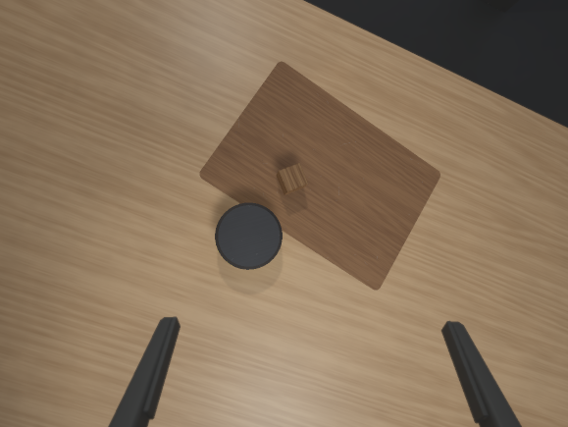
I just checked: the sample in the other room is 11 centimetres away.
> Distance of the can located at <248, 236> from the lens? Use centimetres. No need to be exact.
40
